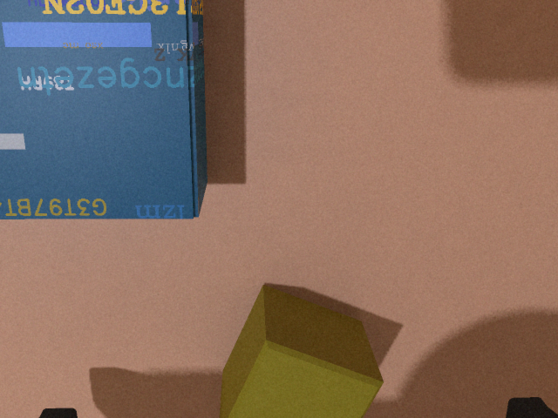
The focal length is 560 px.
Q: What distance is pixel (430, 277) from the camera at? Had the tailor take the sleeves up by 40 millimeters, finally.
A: around 148 millimeters
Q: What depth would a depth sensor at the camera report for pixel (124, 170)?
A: around 108 millimeters
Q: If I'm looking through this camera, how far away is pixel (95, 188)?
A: around 109 millimeters
